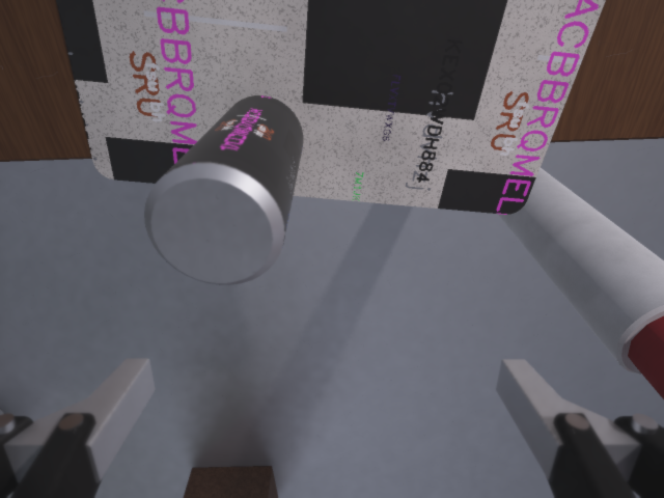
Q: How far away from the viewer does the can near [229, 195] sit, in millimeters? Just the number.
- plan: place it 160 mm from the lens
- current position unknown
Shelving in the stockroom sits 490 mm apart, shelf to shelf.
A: 139
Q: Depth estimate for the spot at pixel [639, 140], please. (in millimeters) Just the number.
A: 1088
